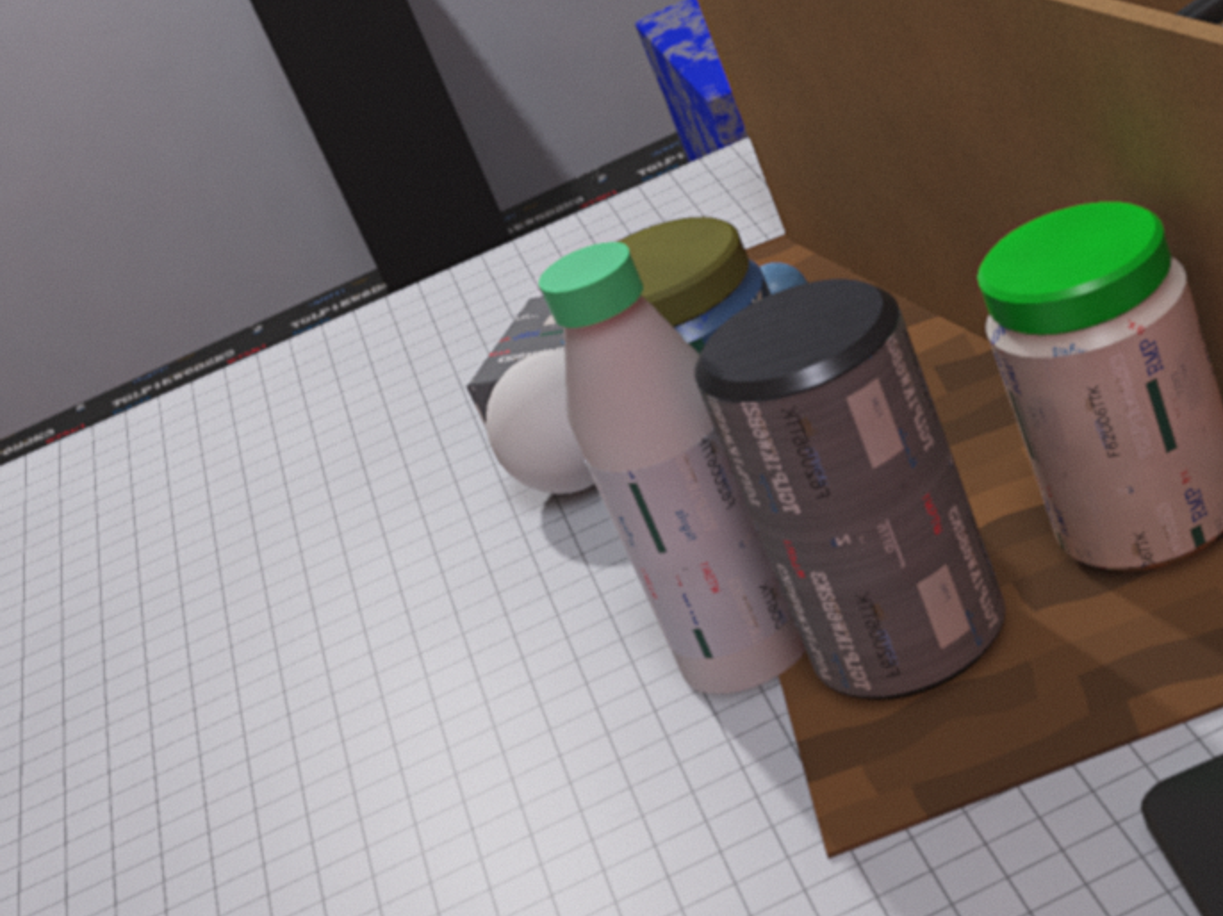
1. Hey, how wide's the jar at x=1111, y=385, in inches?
2.5 inches
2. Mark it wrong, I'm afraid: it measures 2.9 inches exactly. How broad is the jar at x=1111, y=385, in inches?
2.9 inches
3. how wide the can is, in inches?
3 inches
